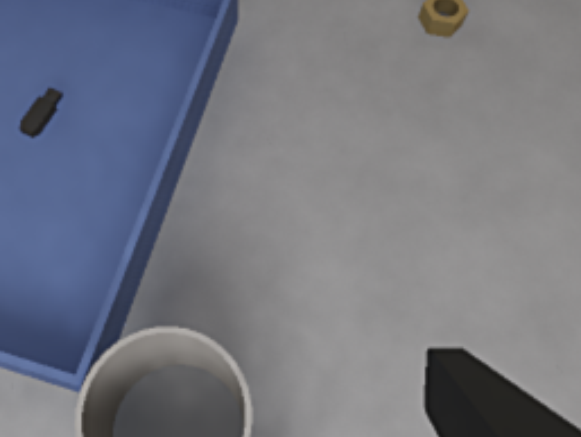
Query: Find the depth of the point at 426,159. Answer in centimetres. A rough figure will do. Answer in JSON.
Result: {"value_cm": 47}
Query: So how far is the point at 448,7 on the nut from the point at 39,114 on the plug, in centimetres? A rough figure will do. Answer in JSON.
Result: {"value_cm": 34}
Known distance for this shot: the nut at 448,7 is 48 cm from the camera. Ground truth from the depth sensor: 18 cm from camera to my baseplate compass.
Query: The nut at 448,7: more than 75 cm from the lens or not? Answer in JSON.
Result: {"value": false}
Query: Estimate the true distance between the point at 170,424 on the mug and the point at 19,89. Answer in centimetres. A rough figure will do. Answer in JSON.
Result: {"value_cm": 26}
